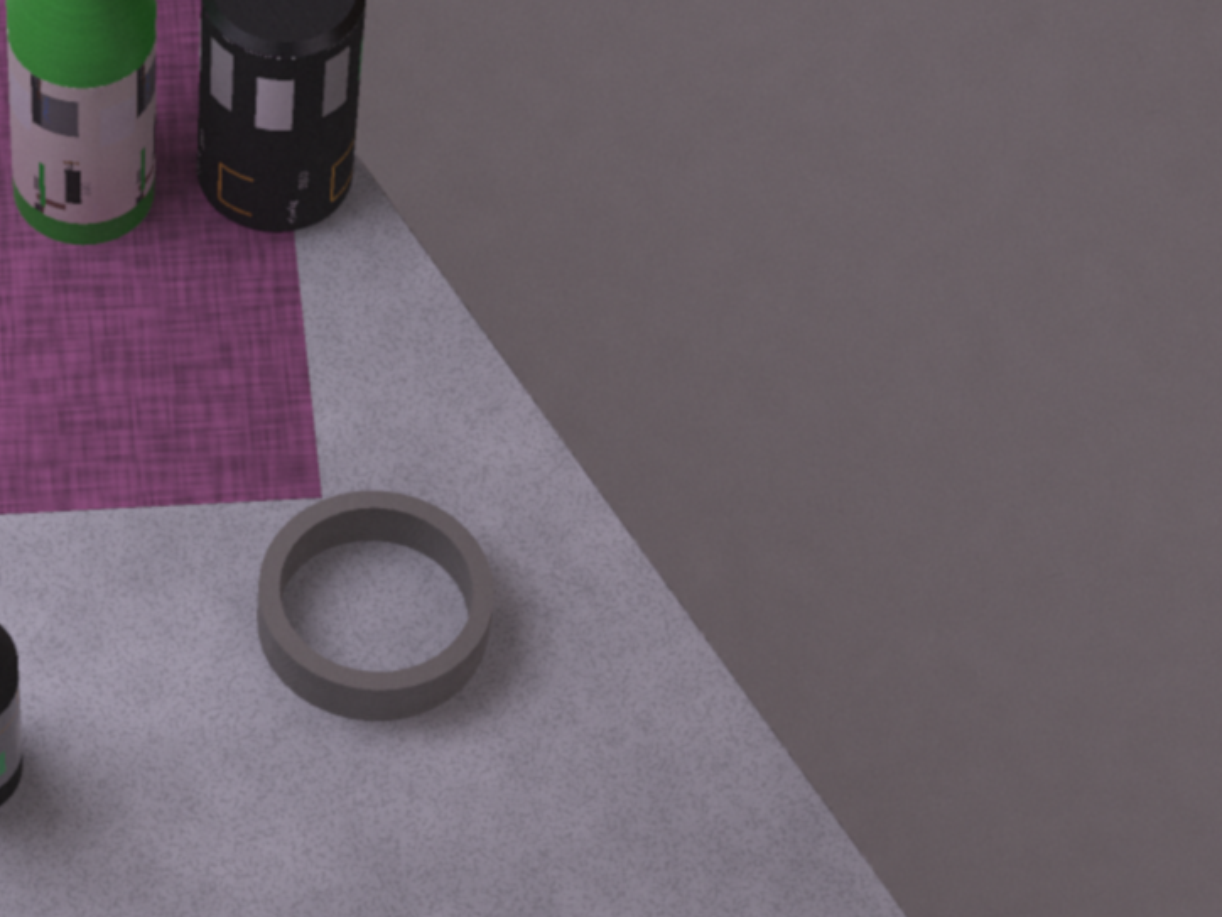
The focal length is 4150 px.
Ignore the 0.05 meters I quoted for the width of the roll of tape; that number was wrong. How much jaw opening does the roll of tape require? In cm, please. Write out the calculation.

Depth ~ 161.9 cm
Opposite edges: (259, 593), (490, 618)
Size in the image = sqrt((490 - 259)**2 + (618 - 593)**2) = 232 px
Actual size = depth * size in the image / focal length = 161.9 * 232 / 4150 = 9.1 cm
